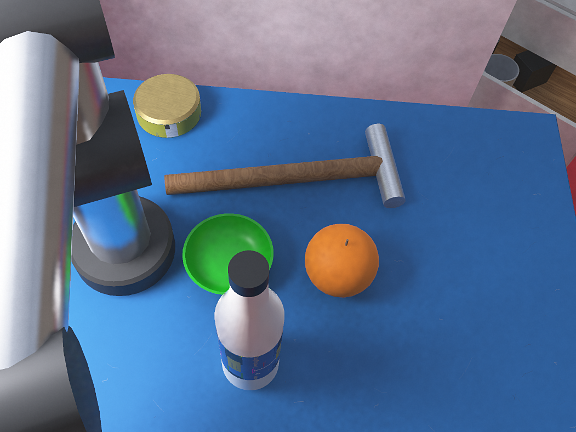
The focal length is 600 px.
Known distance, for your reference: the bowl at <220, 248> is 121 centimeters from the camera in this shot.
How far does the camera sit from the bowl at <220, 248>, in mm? 1210 mm
